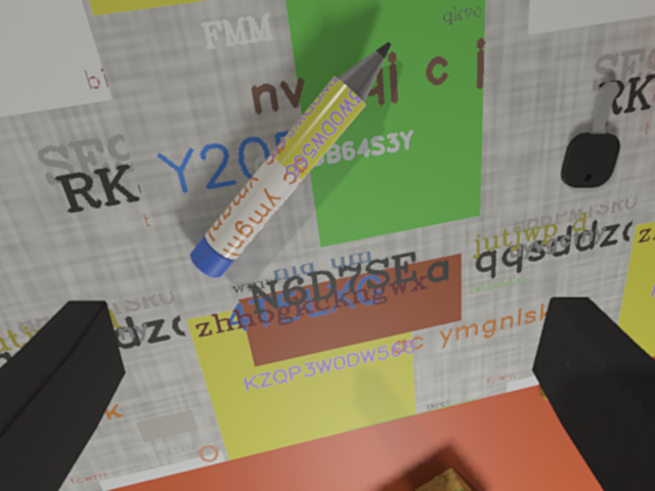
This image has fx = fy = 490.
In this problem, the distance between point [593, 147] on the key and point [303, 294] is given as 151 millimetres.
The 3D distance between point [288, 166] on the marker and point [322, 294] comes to 73 millimetres.
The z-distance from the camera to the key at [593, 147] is 226 millimetres.
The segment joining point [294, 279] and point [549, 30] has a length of 153 millimetres.
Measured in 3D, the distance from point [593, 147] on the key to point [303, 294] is 151 millimetres.
